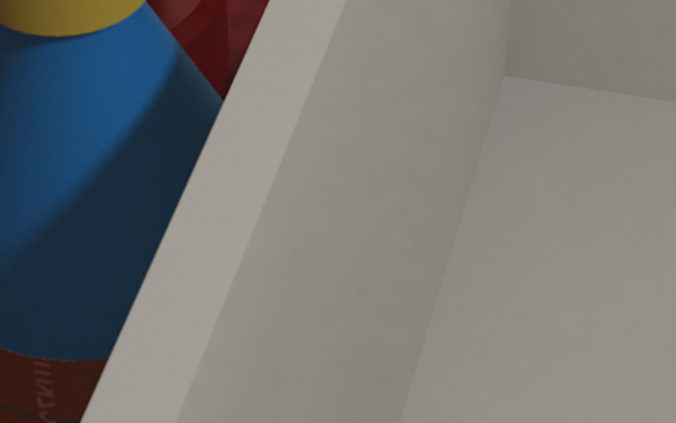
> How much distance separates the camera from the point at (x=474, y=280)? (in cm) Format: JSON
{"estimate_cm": 54}
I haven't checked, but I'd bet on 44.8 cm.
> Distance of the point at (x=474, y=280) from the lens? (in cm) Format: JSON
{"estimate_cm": 54}
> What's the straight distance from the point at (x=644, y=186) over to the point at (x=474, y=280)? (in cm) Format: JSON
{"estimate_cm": 6}
